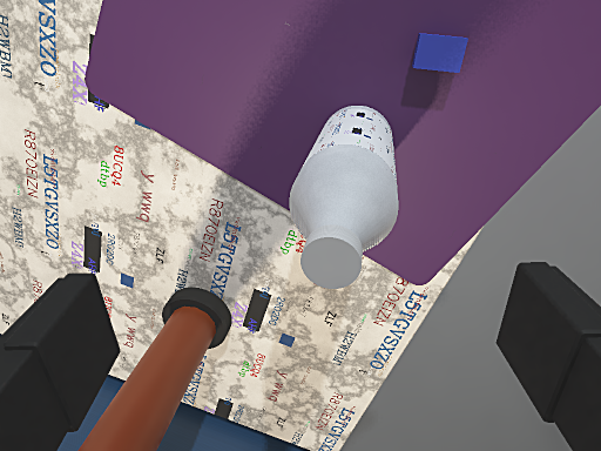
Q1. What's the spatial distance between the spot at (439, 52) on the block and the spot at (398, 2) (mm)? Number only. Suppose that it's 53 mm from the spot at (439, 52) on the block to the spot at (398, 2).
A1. 53

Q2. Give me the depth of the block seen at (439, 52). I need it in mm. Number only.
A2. 315

